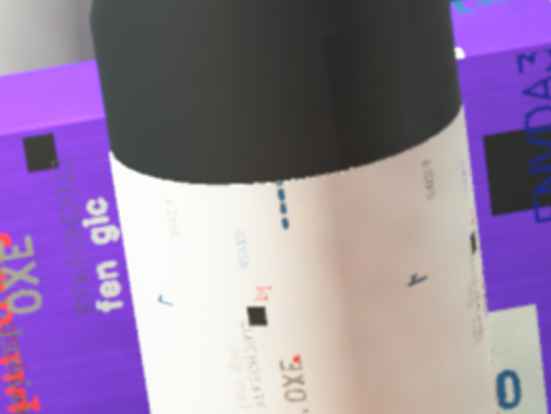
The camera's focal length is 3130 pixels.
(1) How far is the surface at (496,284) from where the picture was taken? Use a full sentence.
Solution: Measured from the camera, the surface at (496,284) is 66.7 centimeters away.
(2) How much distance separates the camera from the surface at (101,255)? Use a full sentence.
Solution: The surface at (101,255) has a depth from the camera of 65.3 centimeters.
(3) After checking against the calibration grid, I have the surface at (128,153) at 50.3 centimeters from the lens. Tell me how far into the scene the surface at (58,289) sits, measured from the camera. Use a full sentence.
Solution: The z-distance from the camera to the surface at (58,289) is 63.8 centimeters.
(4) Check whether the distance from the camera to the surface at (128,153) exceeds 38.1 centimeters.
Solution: yes
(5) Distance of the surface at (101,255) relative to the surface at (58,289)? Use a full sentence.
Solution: Going straight from the surface at (58,289) to the surface at (101,255) covers 1.1 centimeters.
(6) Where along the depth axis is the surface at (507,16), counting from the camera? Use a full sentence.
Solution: The surface at (507,16) sits 65.3 centimeters from the camera.
